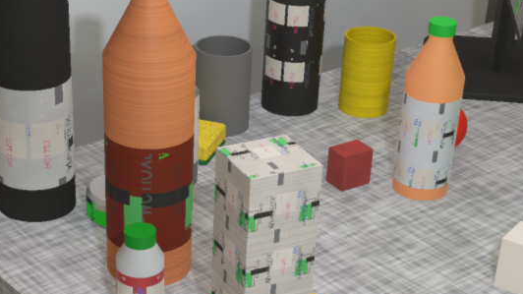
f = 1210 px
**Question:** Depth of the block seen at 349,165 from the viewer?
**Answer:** 140 centimeters

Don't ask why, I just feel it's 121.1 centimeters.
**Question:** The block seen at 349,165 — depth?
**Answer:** 140 centimeters

